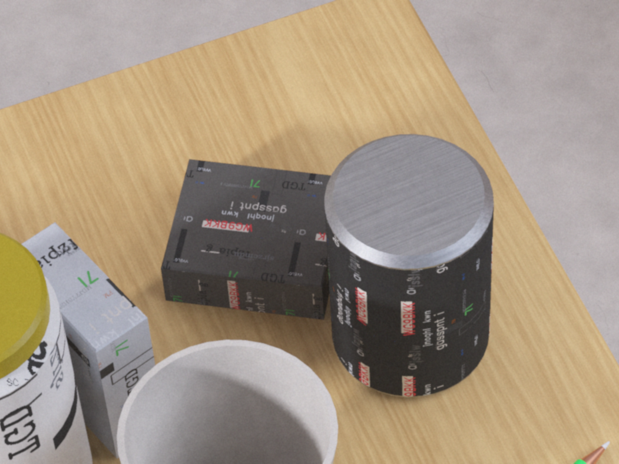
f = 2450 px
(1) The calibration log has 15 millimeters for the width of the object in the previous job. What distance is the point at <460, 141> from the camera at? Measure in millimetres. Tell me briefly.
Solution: Somewhere near 1225 millimeters.
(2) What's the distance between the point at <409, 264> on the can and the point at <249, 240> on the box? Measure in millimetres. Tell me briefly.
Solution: Just about 131 millimeters.
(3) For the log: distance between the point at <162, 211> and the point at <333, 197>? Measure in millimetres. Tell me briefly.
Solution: Straight line: 160 millimeters.
